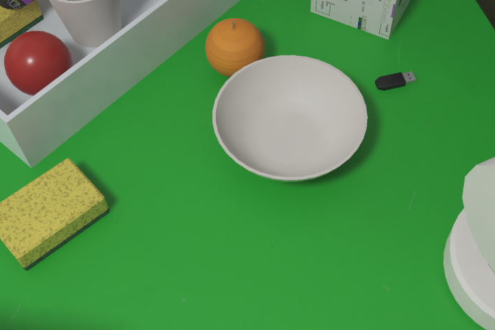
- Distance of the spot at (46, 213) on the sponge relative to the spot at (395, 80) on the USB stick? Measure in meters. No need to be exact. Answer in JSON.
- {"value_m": 0.37}
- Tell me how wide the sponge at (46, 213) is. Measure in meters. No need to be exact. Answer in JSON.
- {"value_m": 0.06}
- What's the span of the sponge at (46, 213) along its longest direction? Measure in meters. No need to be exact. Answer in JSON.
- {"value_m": 0.09}
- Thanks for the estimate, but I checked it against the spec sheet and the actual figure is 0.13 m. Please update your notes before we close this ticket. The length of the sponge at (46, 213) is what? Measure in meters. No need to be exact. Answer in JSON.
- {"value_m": 0.13}
